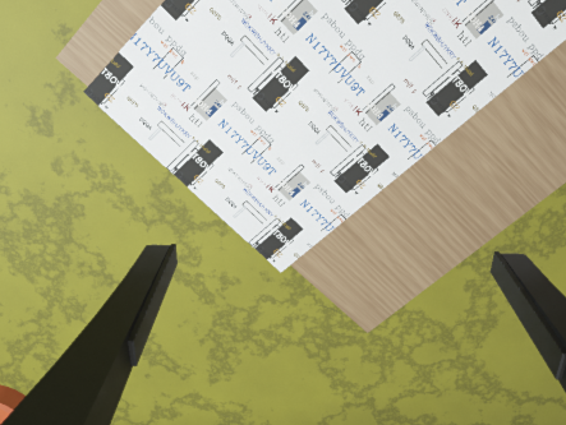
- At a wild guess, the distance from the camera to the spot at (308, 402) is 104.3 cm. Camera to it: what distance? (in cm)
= 49.7
